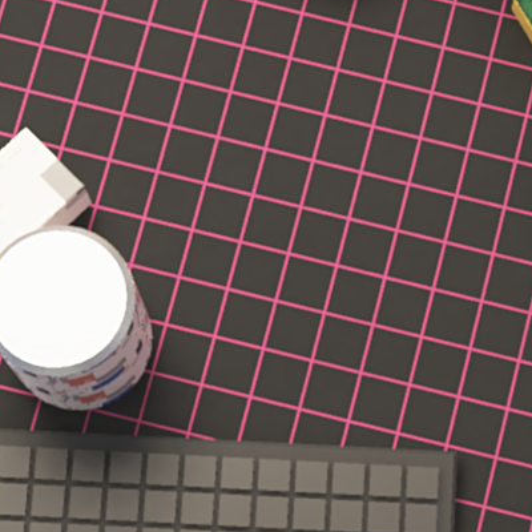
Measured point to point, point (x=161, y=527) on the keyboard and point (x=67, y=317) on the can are 13.7 cm apart.
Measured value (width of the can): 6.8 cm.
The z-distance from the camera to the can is 103.6 cm.
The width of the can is 6.8 cm.
